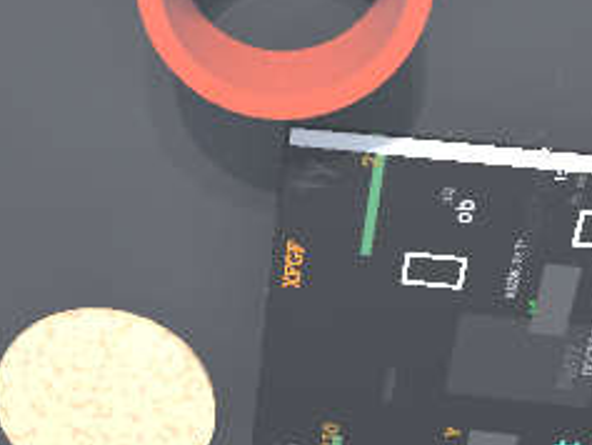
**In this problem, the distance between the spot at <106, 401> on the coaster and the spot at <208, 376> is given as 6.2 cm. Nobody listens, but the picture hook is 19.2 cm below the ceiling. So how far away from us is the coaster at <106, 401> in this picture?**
The z-distance from the camera to the coaster at <106, 401> is 53.7 cm.

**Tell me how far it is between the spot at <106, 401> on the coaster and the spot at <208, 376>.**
Measured in 3D, the distance from the spot at <106, 401> on the coaster to the spot at <208, 376> is 6.2 cm.

